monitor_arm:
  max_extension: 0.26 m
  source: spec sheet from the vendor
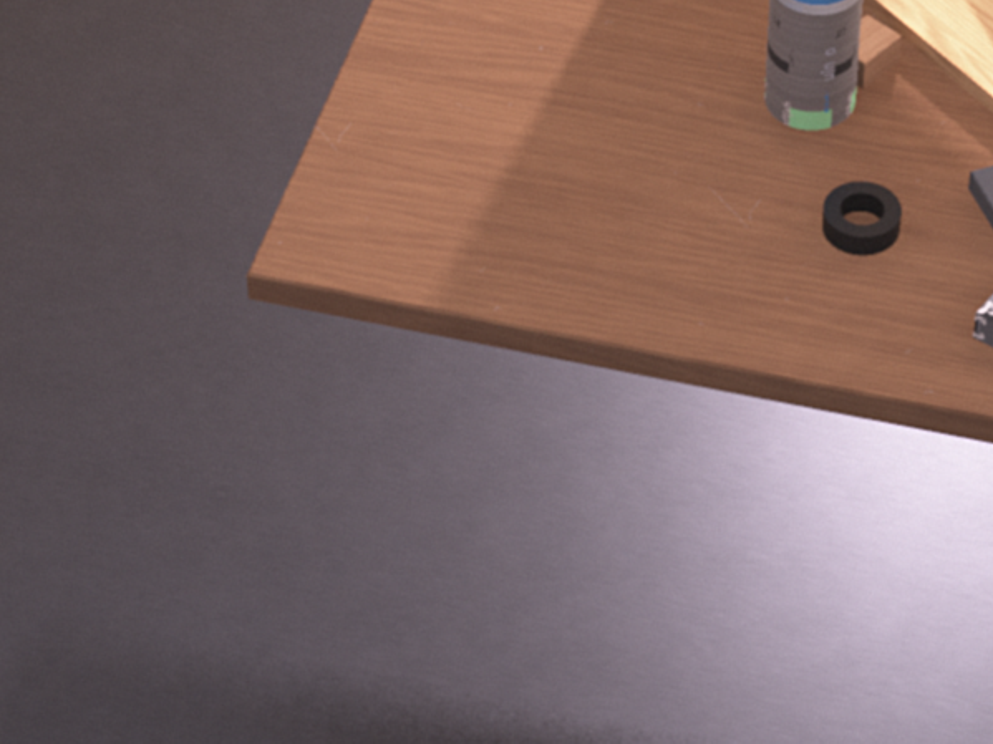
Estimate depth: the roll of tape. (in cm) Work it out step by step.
Physical size ≈ 5.5 cm
Opposite edges: (823, 217), (900, 217)
Size in pixels = 900 - 823 = 77 px
Focal length ≈ 3860 px
Distance = focal length × physical size / size in pixels = 3860 × 5.5 / 77 = 275.7 cm
